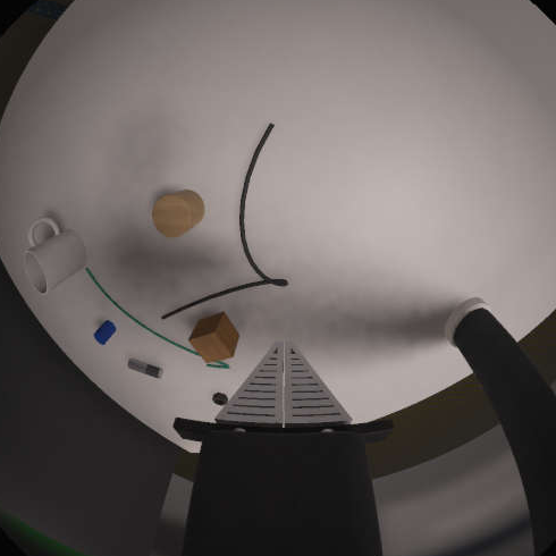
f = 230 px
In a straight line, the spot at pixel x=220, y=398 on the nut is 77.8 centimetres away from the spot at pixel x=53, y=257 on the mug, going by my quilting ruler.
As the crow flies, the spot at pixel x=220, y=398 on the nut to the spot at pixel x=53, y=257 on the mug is 77.8 centimetres.
